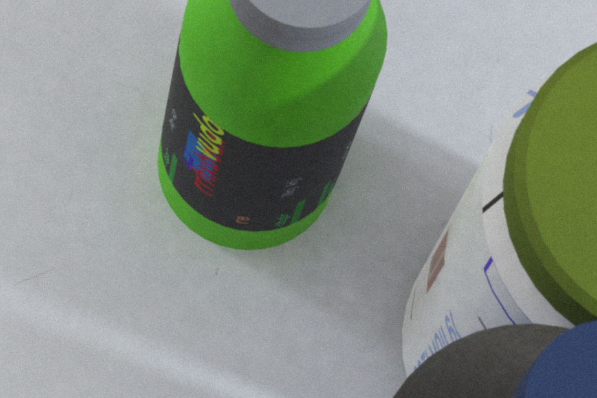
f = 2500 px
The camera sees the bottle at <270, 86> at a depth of 52 cm.
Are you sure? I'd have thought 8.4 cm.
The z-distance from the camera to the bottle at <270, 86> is 52 cm.
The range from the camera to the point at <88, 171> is 61.3 cm.
